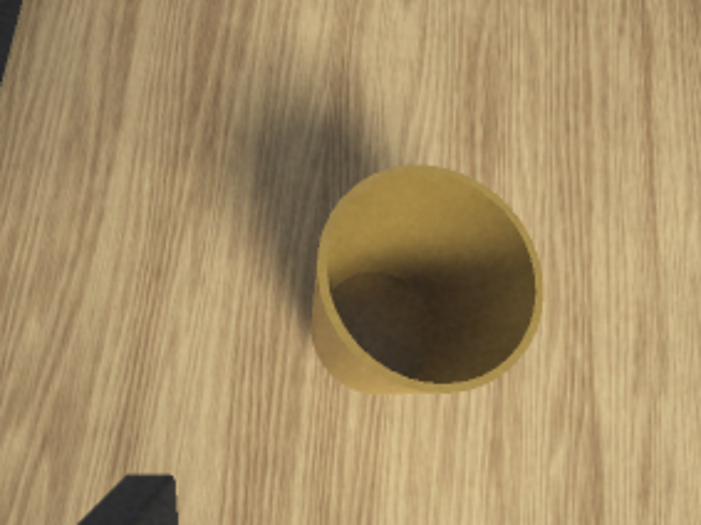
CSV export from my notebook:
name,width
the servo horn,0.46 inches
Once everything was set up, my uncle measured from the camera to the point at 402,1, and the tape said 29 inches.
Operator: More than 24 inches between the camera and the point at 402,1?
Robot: yes
